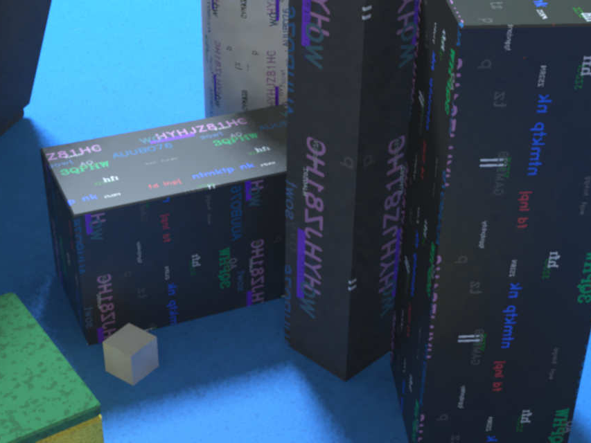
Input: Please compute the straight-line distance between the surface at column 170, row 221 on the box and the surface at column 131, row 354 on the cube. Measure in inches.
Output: 2.5 in
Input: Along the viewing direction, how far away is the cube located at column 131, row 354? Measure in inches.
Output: 19.1 in
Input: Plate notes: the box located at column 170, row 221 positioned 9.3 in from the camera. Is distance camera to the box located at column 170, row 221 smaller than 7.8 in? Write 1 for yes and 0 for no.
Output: 0
